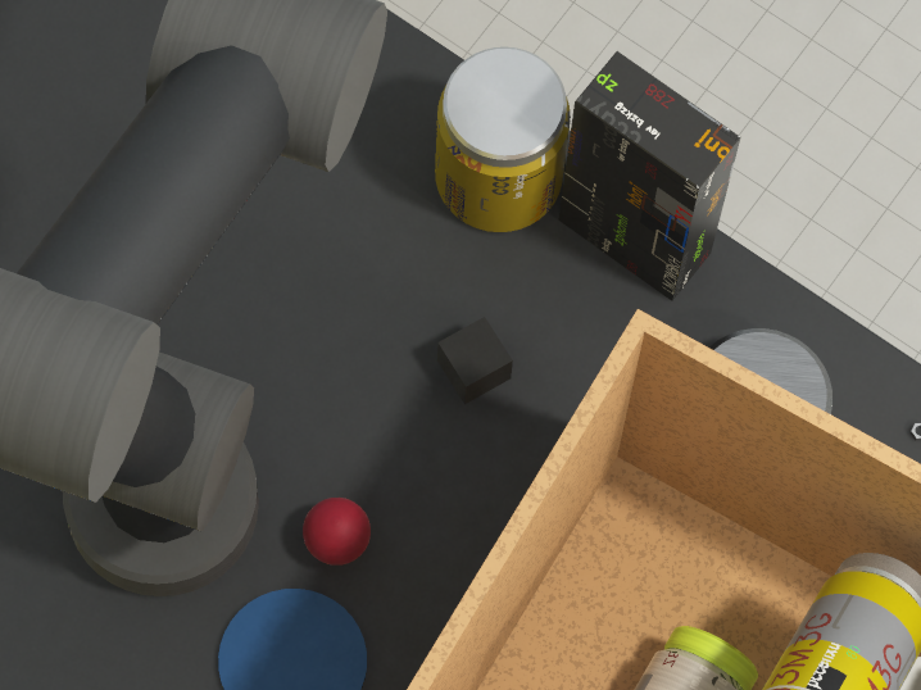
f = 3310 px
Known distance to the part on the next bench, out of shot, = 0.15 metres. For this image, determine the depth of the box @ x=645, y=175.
1.87 metres.
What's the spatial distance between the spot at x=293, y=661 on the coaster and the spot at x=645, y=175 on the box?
0.35 metres.
